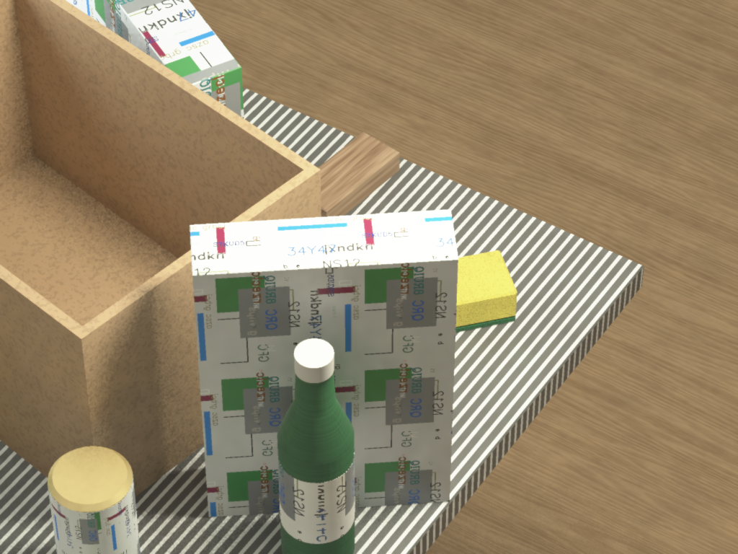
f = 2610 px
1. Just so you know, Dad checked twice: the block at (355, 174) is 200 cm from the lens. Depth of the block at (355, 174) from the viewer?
200 cm
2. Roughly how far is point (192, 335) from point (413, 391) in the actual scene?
About 16 cm
